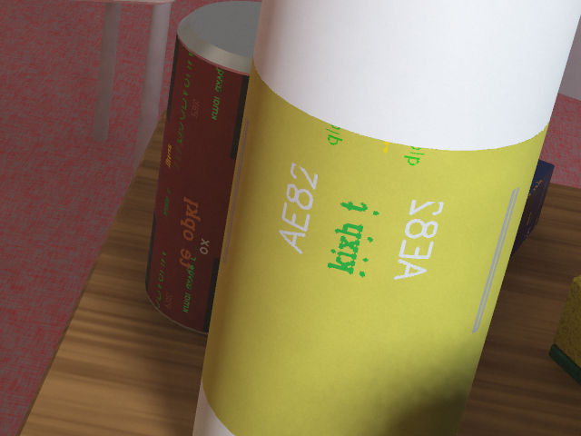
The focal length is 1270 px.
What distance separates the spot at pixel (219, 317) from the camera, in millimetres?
396 mm.
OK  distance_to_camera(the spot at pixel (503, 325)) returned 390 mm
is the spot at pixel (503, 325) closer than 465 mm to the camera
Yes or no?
Yes.
